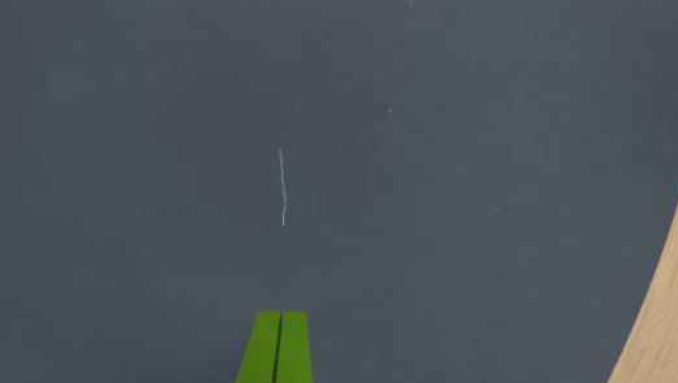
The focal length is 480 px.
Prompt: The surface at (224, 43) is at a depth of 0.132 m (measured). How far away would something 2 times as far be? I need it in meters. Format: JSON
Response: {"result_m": 0.264}

